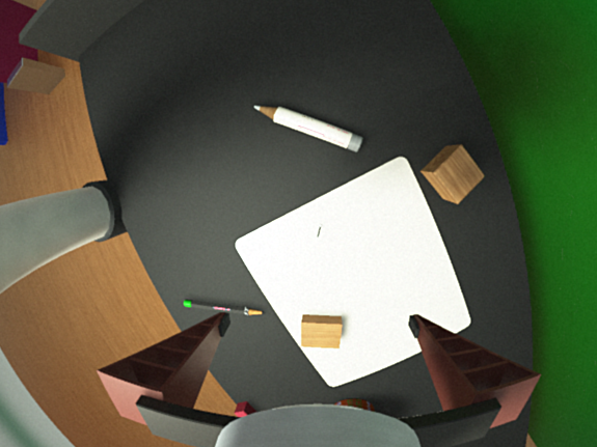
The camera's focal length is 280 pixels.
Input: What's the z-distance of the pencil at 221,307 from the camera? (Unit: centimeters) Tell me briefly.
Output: 35.7 cm.
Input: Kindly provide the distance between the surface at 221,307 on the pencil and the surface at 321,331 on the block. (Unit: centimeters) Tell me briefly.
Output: approx 13.4 cm
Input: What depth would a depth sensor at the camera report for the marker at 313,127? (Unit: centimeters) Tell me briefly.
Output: Roughly 28.6 cm from the viewpoint.
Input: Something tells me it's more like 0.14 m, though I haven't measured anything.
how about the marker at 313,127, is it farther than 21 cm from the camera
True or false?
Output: True
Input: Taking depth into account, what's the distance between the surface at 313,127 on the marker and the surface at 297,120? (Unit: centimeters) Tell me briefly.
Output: I'd say 1.8 cm.
